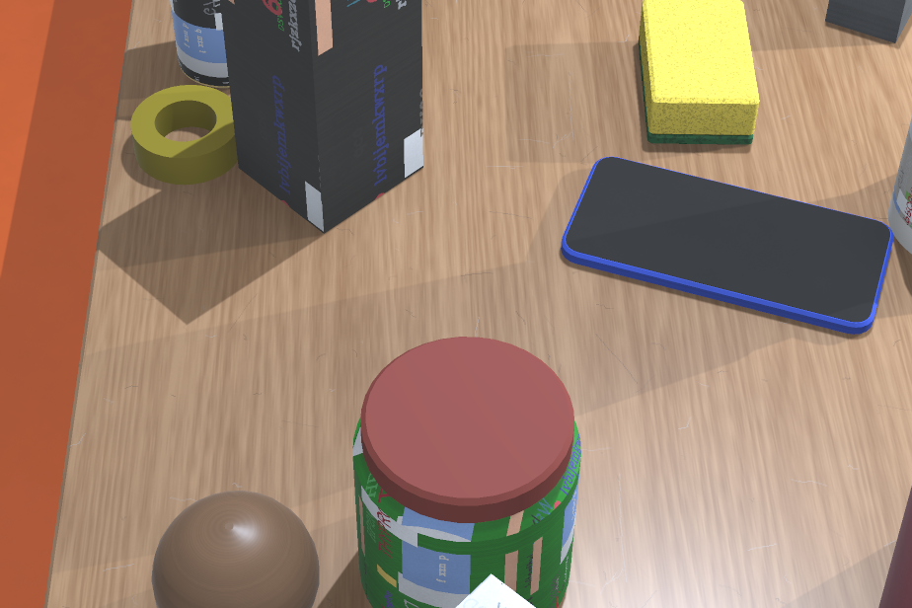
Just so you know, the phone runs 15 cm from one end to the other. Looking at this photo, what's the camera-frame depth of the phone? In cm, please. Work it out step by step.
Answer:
Real span = 15.0 cm (your figure)
Opposite edges: (576, 205), (882, 282)
Apparent span = sqrt((882 - 576)^2 + (282 - 205)^2) = 316 px
Focal length ≈ 1780 px
Depth = focal length * real span / apparent span = 1780 * 15.0 / 316 = 84.5 cm
